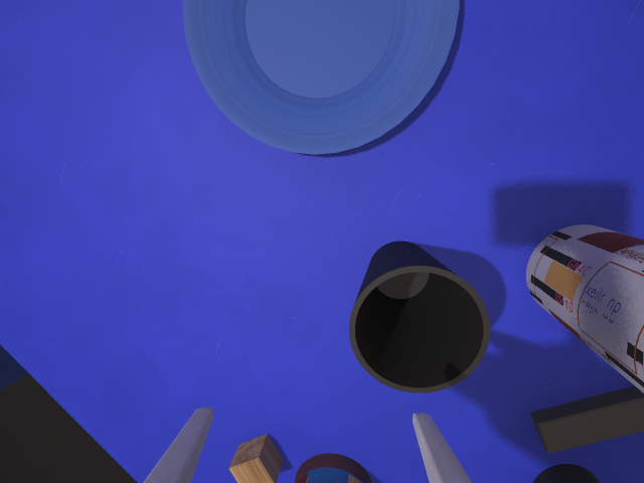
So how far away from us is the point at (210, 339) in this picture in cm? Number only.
30.3
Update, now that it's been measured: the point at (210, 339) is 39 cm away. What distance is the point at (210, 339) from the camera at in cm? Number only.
39
